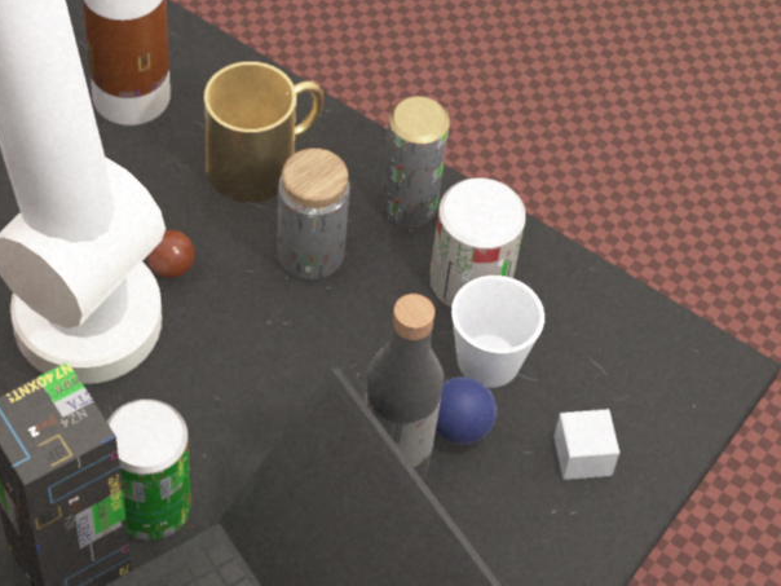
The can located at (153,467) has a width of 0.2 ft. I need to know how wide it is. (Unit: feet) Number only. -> 0.2
